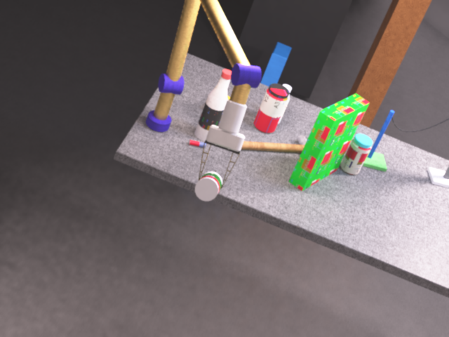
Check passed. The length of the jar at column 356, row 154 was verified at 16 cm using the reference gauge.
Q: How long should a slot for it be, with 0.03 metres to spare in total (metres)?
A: 0.19 metres
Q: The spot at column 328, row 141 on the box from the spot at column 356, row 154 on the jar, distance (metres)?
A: 0.27 metres
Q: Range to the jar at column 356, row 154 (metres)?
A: 3.64 metres
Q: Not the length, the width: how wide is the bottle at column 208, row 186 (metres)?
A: 0.07 metres
